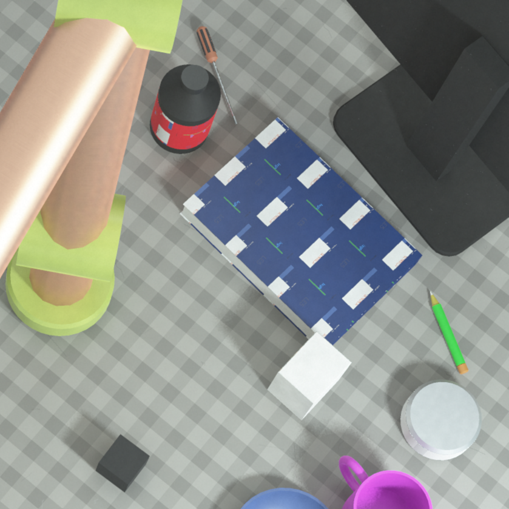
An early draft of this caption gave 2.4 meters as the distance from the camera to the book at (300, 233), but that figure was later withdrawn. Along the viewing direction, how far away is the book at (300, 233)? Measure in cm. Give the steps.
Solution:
Physical span ≈ 15.9 cm
Edges: (251, 283), (347, 184)
Span in the image = √((347 - 251)² + (283 - 184)²) = 138 px
Focal length ≈ 2080 px
Distance from the camera = focal length × physical span / span in the image = 2080 × 15.9 / 138 = 239.7 cm
